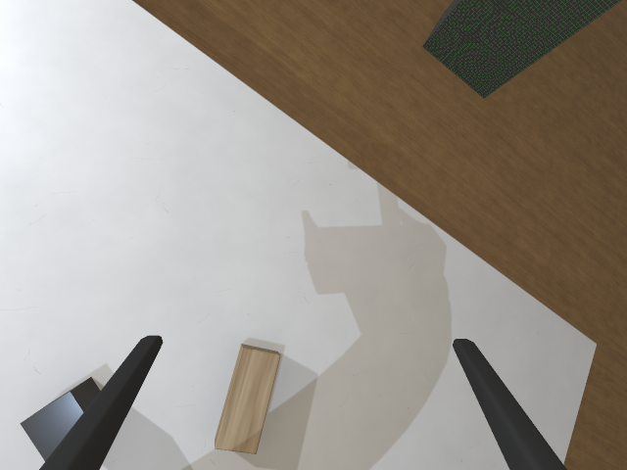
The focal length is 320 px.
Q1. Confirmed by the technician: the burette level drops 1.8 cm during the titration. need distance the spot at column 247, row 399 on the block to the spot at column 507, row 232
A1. 173.6 cm

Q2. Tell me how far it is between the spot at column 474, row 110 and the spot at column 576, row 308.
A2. 120.1 cm

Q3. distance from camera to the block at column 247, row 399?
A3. 30.1 cm

